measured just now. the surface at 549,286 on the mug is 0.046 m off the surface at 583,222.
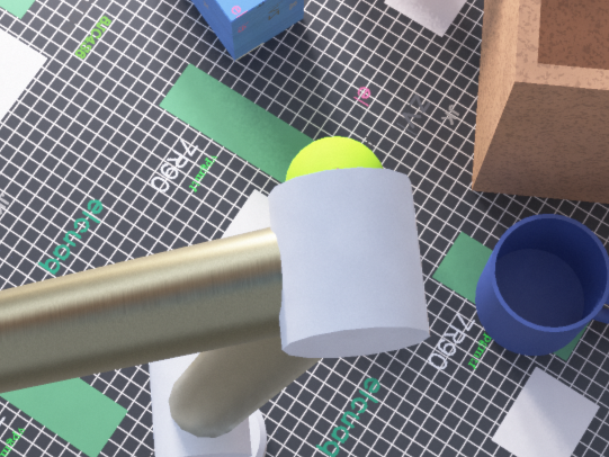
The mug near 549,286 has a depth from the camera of 0.87 m.
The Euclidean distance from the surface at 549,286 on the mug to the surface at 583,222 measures 0.046 m.
